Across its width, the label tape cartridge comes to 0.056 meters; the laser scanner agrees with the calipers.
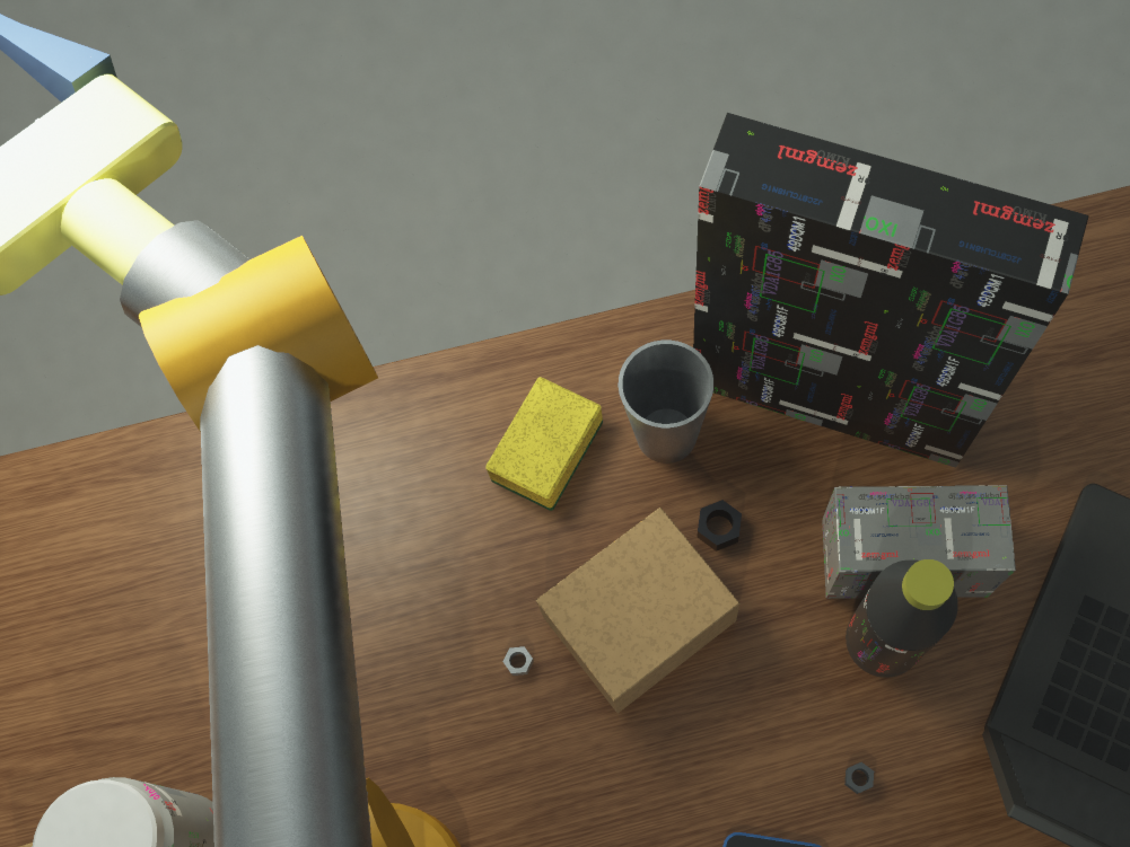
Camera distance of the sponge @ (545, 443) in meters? 0.94
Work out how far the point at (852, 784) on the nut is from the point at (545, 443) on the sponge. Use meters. 0.34
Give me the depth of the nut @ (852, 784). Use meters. 0.88
